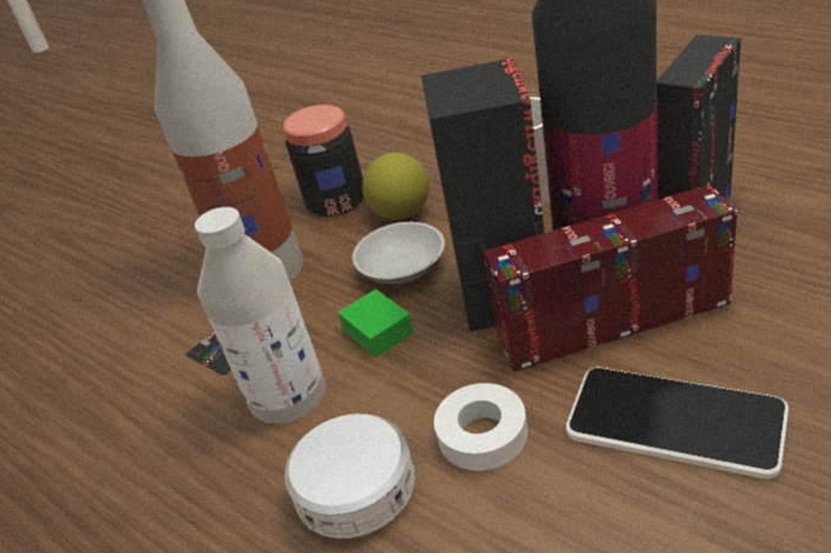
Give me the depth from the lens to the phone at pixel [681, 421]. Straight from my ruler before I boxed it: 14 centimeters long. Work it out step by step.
Actual size = 14.0 cm (from the question)
Opposite edges: (576, 398), (783, 440)
Size in the image = sqrt((783 - 576)^2 + (440 - 398)^2) = 211 px
Focal length: about 820 px
Distance = focal length * actual size / size in the image = 820 * 14.0 / 211 = 54.4 cm
